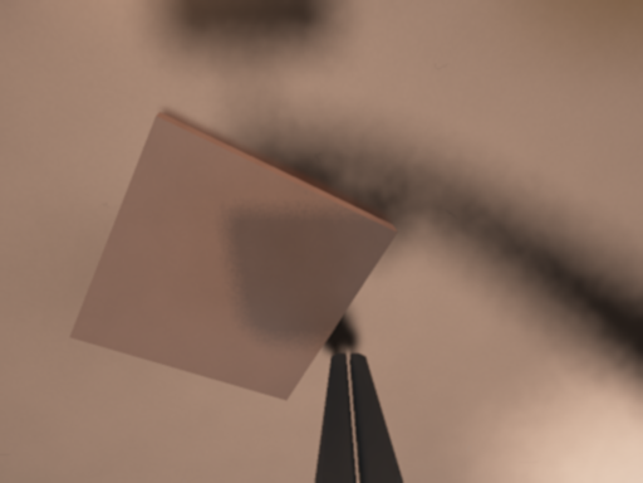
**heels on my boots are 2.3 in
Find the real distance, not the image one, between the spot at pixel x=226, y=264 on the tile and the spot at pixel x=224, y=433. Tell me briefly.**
About 2.4 in.

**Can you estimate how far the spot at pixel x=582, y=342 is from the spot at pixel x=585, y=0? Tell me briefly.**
Around 3.7 in.

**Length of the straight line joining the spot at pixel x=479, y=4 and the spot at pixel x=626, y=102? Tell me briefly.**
Roughly 1.7 in in a straight line.

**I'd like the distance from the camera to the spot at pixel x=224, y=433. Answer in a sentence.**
It's roughly 5 in from the lens.

